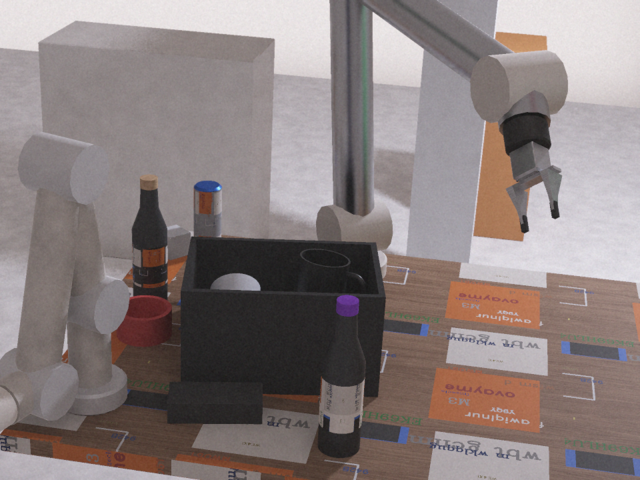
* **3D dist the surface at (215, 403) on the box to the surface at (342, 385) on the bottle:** 0.2 m
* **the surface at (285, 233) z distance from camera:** 4.3 m
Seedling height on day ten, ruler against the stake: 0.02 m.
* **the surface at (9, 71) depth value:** 6.2 m
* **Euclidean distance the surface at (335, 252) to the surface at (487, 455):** 0.4 m
